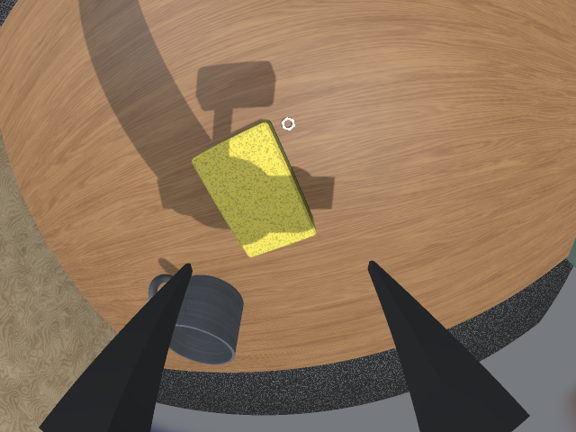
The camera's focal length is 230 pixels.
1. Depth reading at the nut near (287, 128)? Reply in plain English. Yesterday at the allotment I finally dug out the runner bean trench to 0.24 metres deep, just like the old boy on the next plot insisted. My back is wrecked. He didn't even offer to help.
I'd estimate 0.177 metres.
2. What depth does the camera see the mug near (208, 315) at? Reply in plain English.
0.211 metres from the camera.
